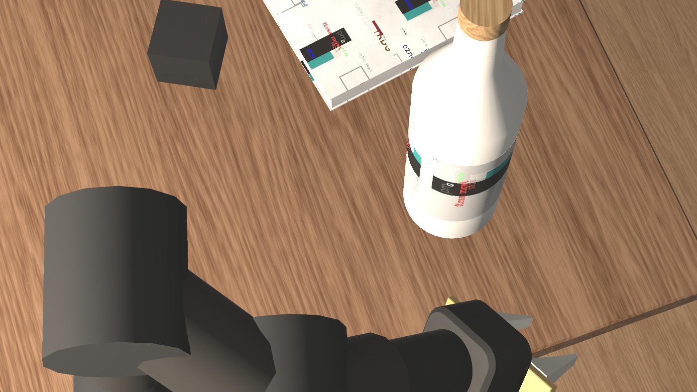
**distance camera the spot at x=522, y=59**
about 1.007 meters

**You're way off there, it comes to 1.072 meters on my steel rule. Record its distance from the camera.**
1.072 meters

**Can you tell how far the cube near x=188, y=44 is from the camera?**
about 1.022 meters

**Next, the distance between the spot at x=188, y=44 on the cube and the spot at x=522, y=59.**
about 0.294 meters

